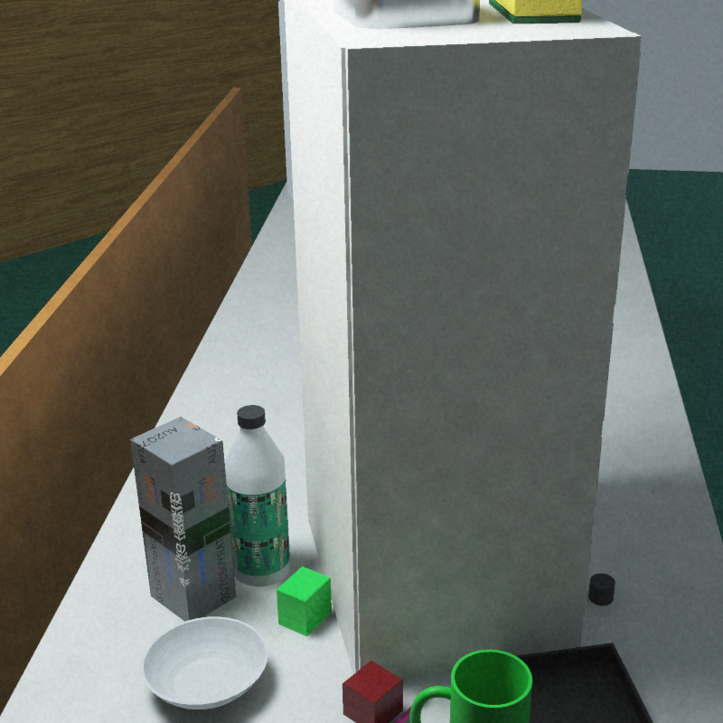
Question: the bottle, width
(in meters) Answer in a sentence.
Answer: That'd be about 0.064m.

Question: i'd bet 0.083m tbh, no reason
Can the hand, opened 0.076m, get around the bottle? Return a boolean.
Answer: true

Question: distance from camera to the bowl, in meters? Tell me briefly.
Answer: Maybe 1.165m.

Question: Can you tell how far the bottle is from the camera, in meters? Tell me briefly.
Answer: 1.227m.

